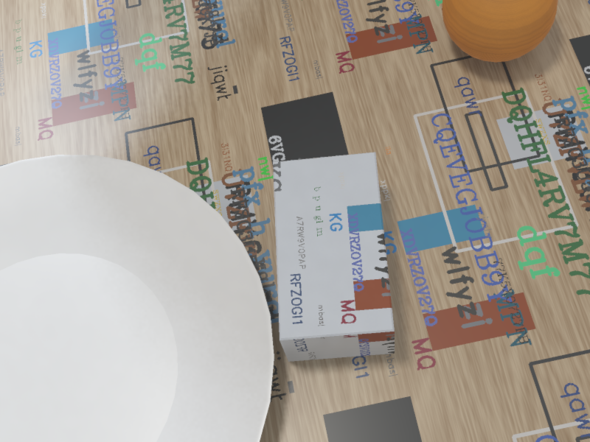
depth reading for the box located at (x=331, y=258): 41 cm
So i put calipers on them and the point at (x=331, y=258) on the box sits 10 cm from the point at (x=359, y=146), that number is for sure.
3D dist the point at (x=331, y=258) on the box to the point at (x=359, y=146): 10 cm
